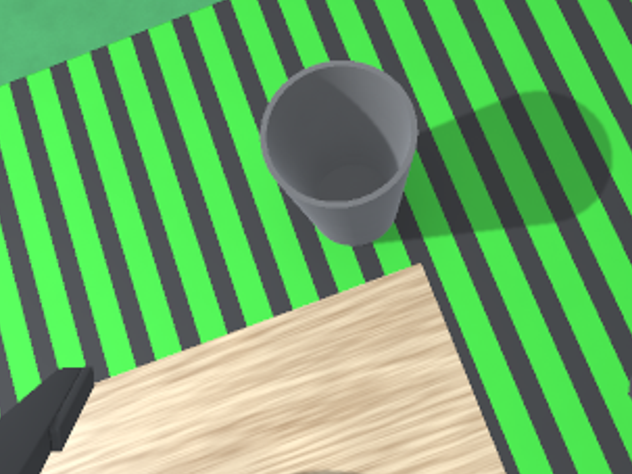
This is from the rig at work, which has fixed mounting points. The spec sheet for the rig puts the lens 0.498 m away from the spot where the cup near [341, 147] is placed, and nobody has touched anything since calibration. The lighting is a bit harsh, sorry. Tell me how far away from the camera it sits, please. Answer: 0.498 m
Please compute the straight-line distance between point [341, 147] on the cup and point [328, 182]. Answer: Around 0.029 m
